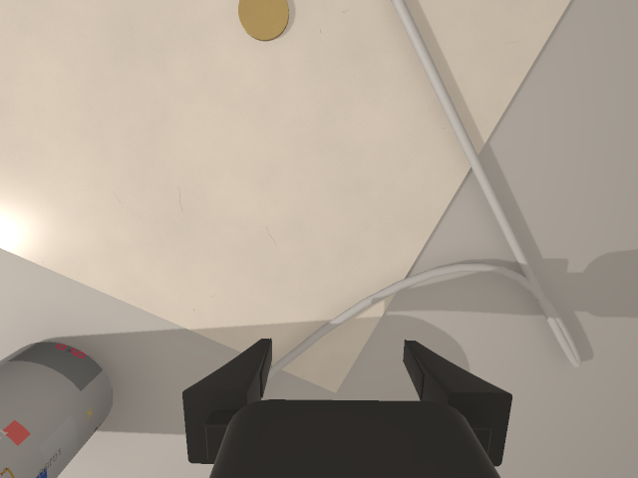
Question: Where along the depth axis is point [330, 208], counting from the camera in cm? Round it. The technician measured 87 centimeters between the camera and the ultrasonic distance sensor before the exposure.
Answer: Point [330, 208] is at a depth of 17 centimeters.

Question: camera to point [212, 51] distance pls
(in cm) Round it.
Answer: The range from the camera to point [212, 51] is 15 centimeters.

